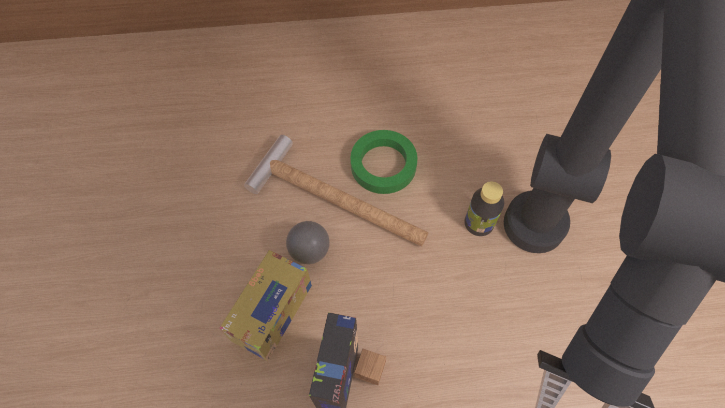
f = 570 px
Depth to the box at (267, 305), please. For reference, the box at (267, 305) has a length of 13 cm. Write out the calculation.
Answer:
Actual size = 13.0 cm (given)
Opposite edges: (242, 347), (291, 261)
Apparent size = √((291 - 242)² + (347 - 261)²) = 99 px
Distance = focal length × actual size / apparent size = 570 × 13.0 / 99 = 74.8 cm
